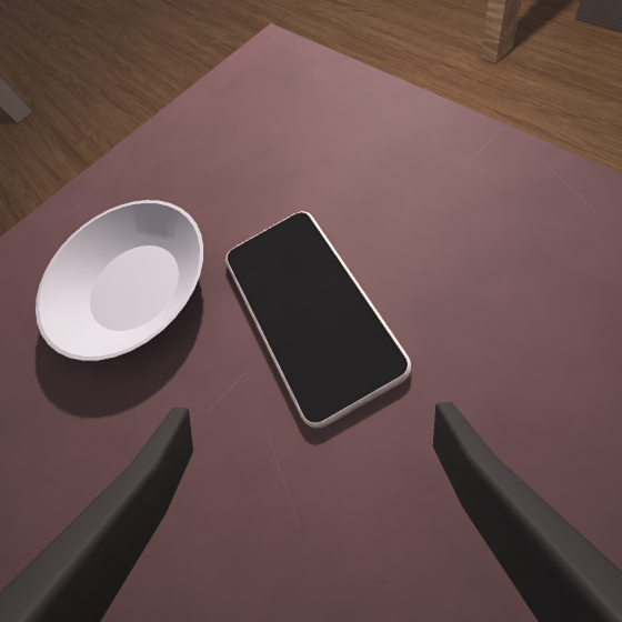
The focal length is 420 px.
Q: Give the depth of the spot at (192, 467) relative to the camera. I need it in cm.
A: 27 centimeters
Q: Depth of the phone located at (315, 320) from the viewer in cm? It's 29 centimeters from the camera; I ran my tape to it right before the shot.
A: 29 centimeters
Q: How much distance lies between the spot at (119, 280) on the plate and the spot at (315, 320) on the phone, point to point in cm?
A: 17.9 centimeters
